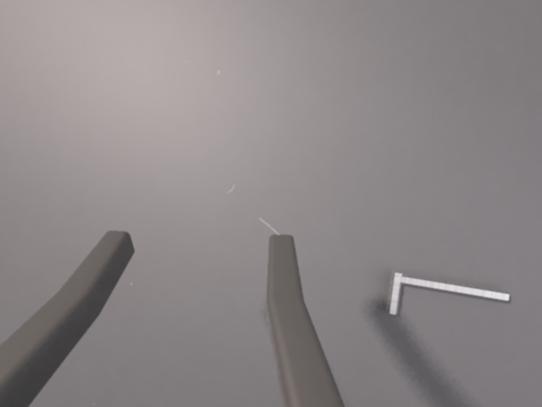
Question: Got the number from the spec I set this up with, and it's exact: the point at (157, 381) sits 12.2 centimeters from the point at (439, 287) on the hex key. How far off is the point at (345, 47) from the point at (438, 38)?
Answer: about 3.5 centimeters

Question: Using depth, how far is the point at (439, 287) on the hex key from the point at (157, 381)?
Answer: 12.2 centimeters

